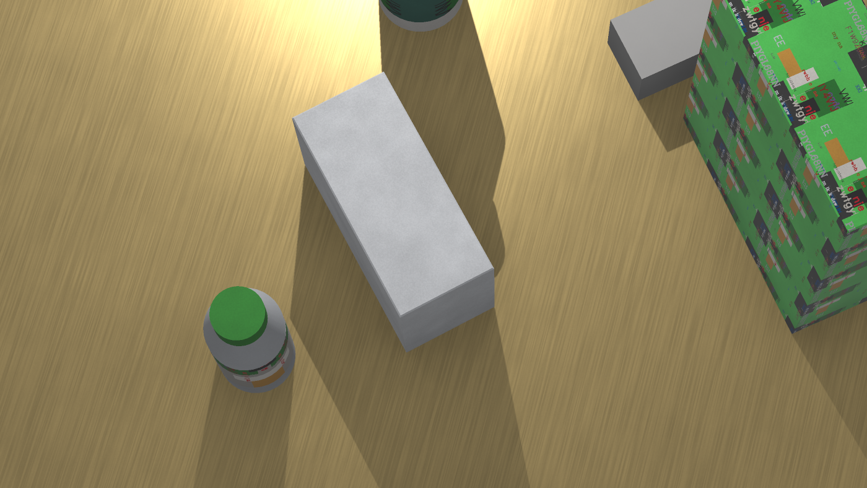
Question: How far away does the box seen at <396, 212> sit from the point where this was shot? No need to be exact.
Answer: roughly 116 centimetres

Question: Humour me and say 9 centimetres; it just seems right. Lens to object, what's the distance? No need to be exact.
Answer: roughly 116 centimetres

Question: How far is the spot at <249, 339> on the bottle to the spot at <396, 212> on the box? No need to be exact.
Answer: roughly 11 centimetres

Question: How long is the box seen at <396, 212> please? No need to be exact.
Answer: roughly 15 centimetres

